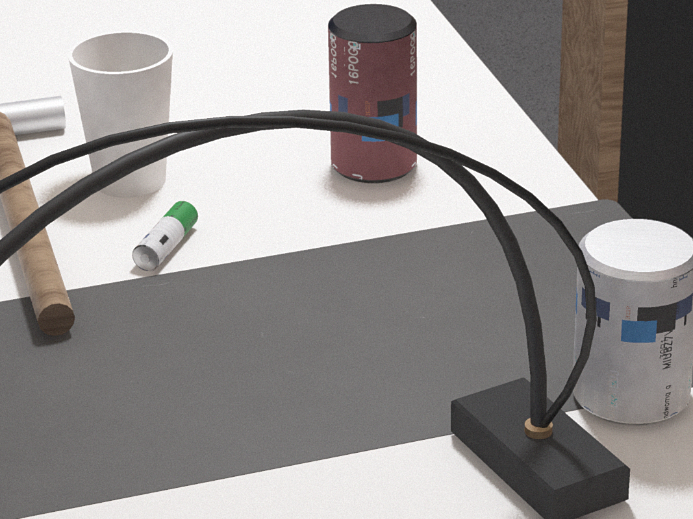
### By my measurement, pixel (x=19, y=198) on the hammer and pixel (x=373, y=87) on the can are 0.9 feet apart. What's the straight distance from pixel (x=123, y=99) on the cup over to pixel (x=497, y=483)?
1.5 feet.

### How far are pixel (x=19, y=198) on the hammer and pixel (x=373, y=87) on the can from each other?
0.9 feet.

